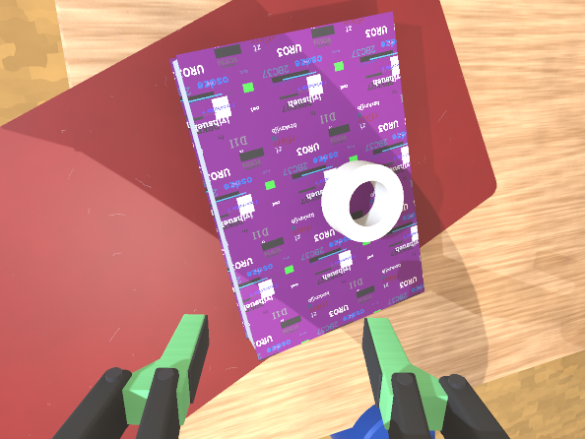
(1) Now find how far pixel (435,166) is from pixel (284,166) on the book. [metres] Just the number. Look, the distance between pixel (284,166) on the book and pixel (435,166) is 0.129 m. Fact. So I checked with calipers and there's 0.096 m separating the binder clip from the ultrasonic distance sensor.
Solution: 0.129
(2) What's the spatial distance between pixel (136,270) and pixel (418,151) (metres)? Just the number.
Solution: 0.2
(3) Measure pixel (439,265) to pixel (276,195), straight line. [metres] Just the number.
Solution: 0.162
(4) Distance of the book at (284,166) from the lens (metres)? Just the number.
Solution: 0.243
